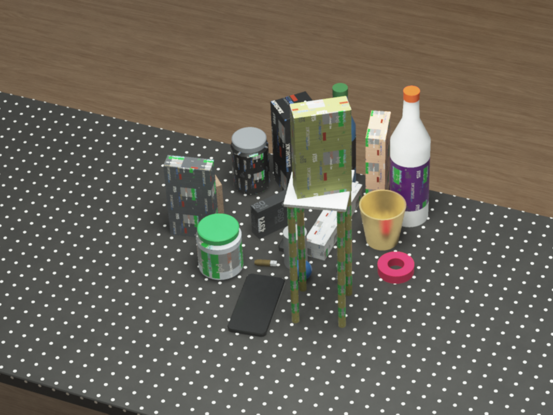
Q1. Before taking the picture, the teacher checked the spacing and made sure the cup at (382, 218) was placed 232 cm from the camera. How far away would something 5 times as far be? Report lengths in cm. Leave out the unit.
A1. 1160

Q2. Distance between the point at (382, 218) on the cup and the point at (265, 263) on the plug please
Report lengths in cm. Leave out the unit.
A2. 19

